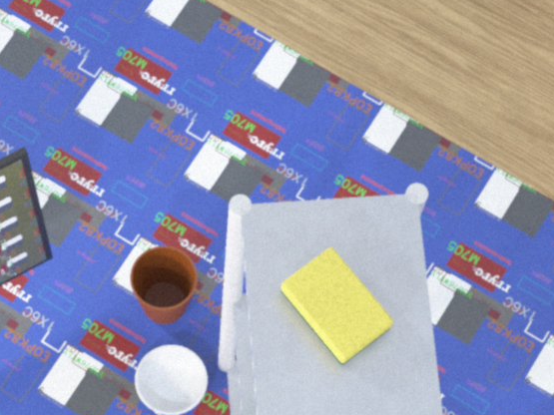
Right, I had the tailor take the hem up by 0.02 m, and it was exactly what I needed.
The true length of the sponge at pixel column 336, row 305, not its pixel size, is 0.1 m.
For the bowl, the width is 0.09 m.
